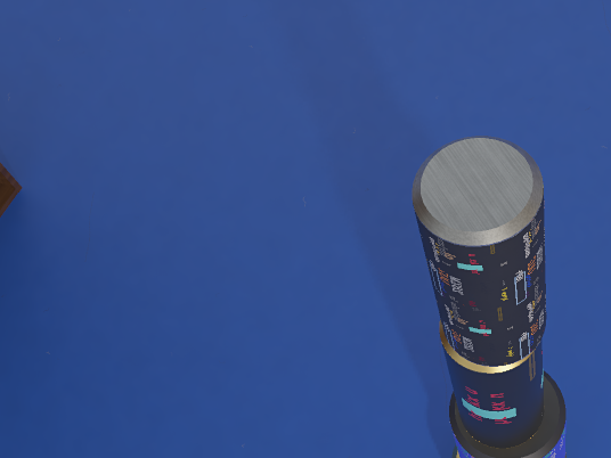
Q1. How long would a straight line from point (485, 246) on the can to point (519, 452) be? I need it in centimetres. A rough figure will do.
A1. The distance is about 26 centimetres.

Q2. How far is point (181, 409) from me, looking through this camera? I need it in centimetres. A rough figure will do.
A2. Its depth is about 82 centimetres.

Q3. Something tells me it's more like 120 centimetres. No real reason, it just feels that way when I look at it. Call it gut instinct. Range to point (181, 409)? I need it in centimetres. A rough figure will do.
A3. It's roughly 82 centimetres from the lens.

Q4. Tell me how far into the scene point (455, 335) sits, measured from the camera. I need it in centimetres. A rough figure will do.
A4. Around 47 centimetres.

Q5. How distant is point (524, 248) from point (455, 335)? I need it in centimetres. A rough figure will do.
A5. Roughly 9 centimetres in a straight line.

